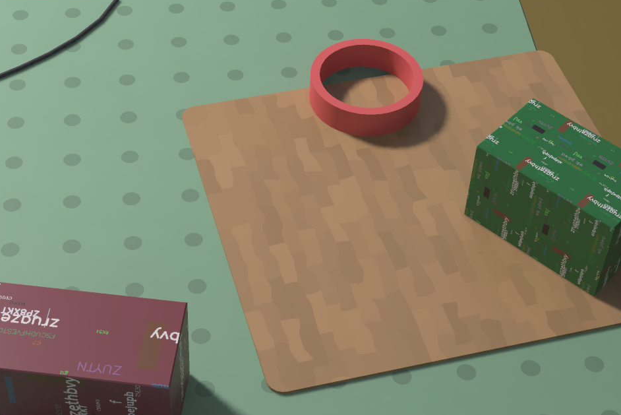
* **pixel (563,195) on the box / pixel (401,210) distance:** 13.7 centimeters
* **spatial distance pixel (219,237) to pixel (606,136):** 120.8 centimeters
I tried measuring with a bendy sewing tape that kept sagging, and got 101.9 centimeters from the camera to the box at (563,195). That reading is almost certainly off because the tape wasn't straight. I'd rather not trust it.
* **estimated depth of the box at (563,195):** 96.5 centimeters
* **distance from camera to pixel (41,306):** 87.7 centimeters
